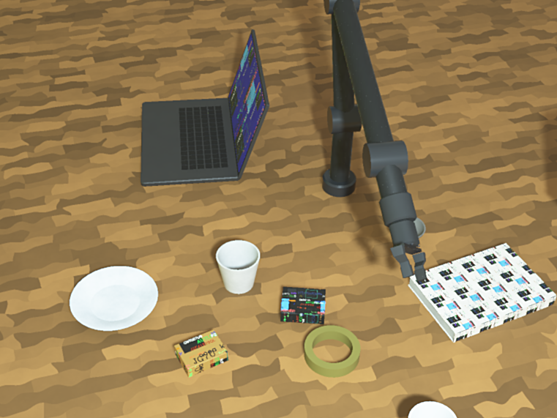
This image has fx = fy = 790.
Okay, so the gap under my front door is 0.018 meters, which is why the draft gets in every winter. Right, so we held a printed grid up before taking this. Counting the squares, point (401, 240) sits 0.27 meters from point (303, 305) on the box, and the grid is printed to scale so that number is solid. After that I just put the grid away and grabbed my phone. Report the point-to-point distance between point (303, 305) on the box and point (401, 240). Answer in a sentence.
Between point (303, 305) on the box and point (401, 240), the distance is 0.27 meters.

